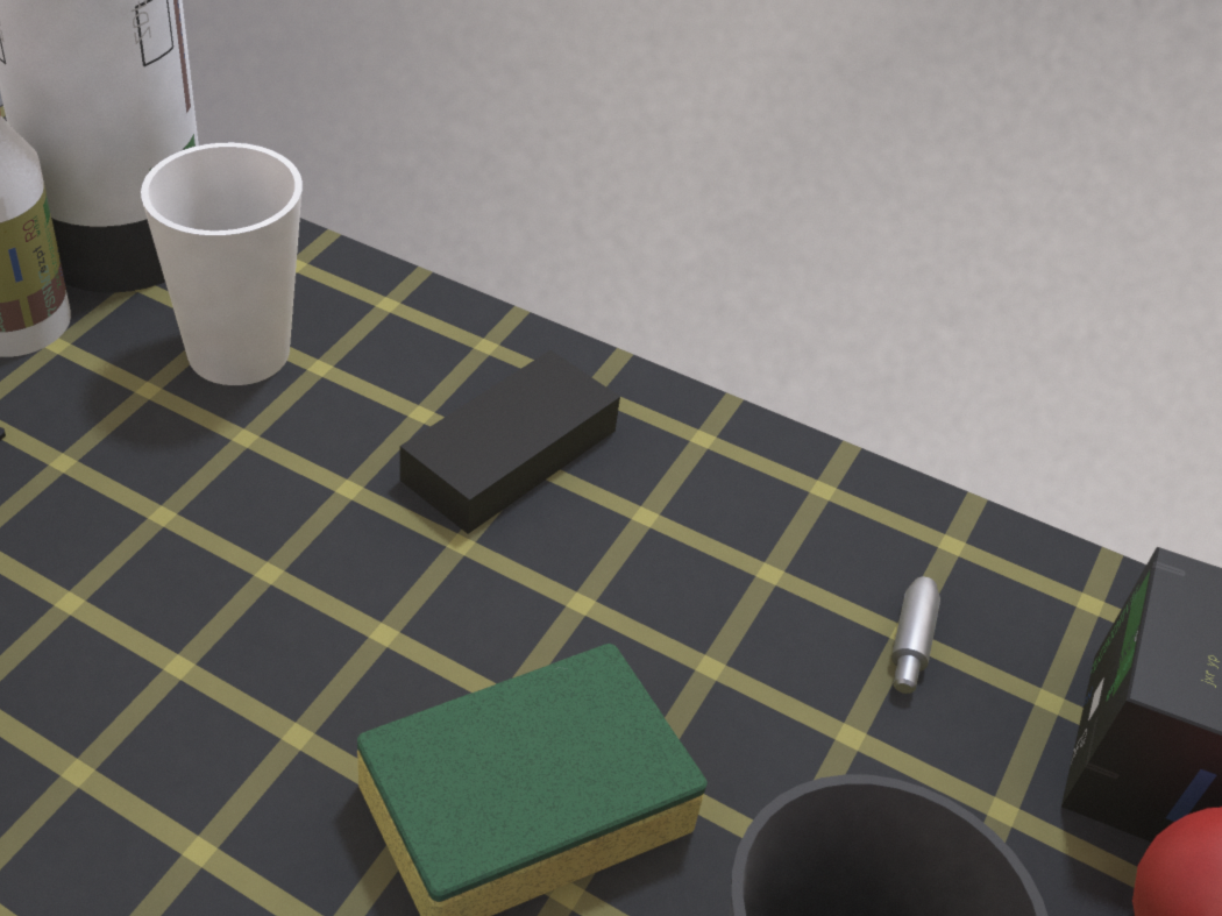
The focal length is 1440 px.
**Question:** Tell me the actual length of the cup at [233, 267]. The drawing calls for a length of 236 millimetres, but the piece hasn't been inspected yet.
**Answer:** 106 millimetres

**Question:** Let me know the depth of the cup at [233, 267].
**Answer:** 604 millimetres

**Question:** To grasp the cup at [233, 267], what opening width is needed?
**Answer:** 59 millimetres

